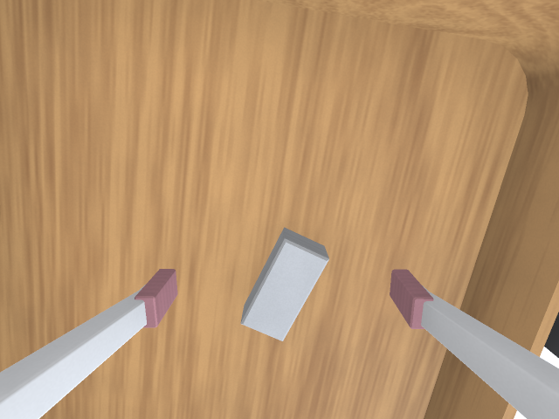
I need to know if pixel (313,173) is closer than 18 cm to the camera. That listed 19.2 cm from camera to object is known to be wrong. yes
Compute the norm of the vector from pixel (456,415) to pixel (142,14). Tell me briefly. About 23.2 cm apart.
